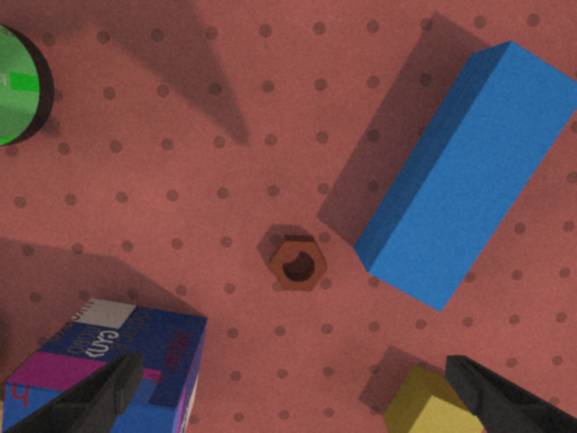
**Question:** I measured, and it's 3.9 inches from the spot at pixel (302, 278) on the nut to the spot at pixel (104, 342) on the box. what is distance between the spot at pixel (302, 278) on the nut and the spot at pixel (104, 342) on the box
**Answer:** I get 3.9 inches.

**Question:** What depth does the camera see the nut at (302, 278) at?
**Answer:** Depth: 9.6 inches.

